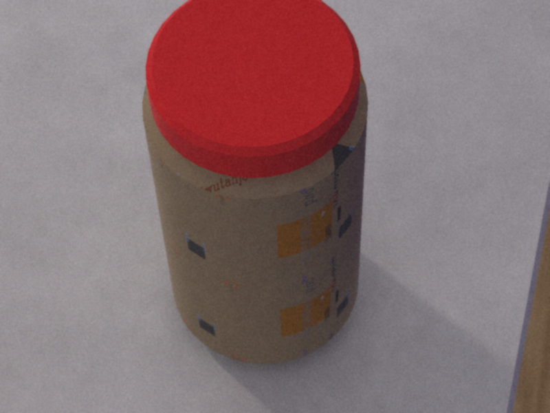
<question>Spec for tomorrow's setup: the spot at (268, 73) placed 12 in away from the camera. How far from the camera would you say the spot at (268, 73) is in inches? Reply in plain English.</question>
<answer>The spot at (268, 73) sits about 17 in away.</answer>
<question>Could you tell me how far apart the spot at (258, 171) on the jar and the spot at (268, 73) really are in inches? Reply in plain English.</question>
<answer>Roughly 1 in in a straight line.</answer>
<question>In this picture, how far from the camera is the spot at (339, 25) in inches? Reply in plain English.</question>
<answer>Looks like 17 in.</answer>
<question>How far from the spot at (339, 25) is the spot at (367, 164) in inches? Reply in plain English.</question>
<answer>~6 in</answer>
